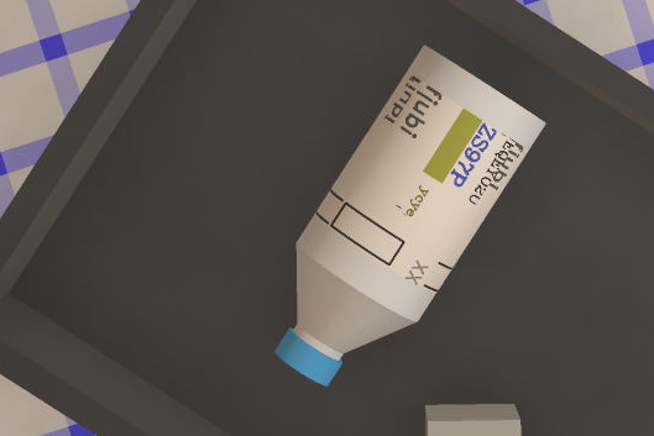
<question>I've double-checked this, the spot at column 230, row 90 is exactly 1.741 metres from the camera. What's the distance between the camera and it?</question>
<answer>1.741 metres</answer>
